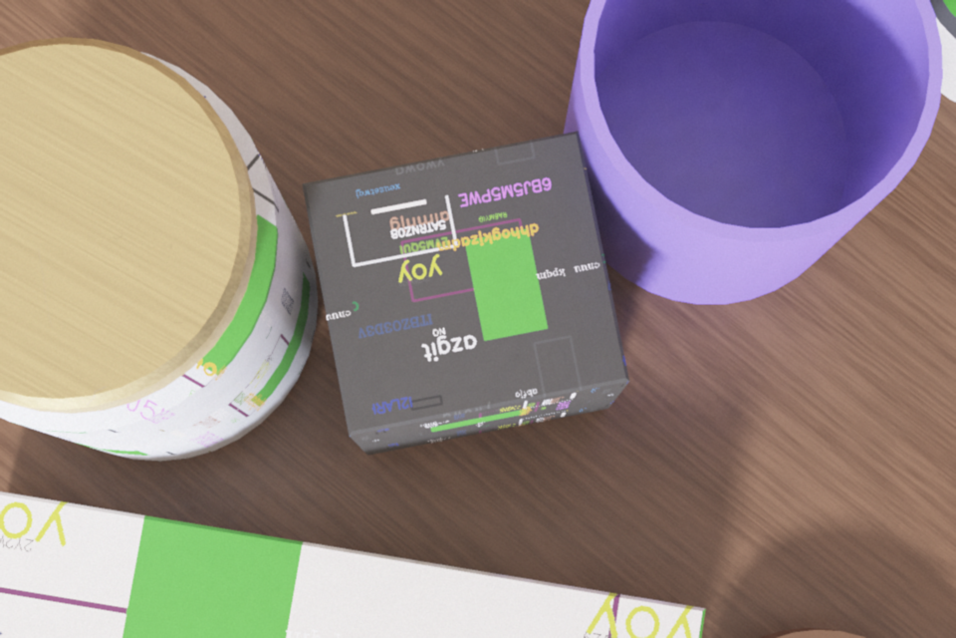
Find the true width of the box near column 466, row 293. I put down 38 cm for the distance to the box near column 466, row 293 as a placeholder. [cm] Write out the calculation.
Depth ≈ 47.3 cm
Endpoints: (328, 320), (605, 267)
Size in the image = sqrt((605 - 328)^2 + (320 - 267)^2) = 282 px
Focal length ≈ 2060 px
Real size = depth * size in the image / focal length = 47.3 * 282 / 2060 = 6.5 cm
